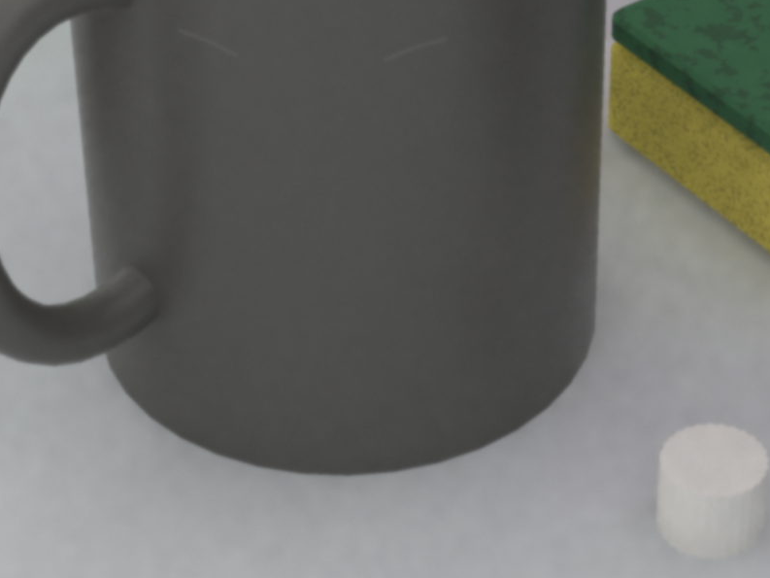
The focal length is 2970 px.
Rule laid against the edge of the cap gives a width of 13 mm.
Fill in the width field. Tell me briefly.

13 mm

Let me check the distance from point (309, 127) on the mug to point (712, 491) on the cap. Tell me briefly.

Straight line: 67 mm.

